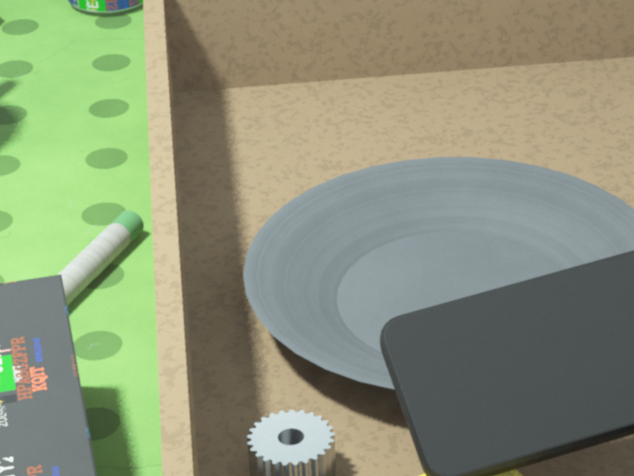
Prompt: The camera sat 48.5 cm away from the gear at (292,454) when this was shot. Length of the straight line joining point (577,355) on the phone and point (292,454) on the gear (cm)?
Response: 8.5

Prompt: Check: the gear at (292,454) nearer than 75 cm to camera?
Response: yes

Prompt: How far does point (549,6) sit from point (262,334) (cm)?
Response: 21.7

